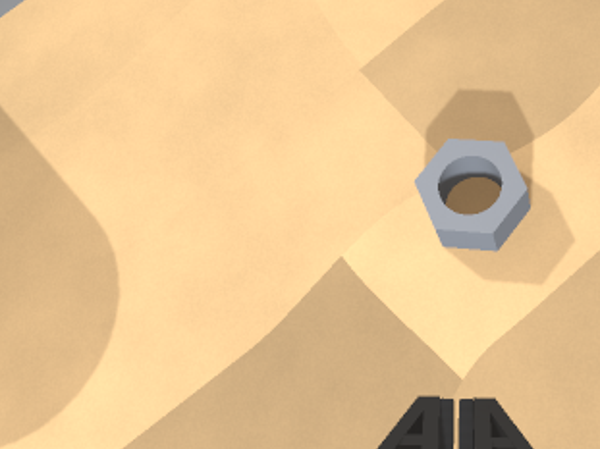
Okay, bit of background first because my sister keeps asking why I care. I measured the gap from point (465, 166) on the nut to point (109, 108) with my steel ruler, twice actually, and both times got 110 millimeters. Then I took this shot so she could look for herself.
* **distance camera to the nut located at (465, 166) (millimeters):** 239
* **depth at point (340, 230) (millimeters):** 251
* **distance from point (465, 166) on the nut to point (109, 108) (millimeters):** 110
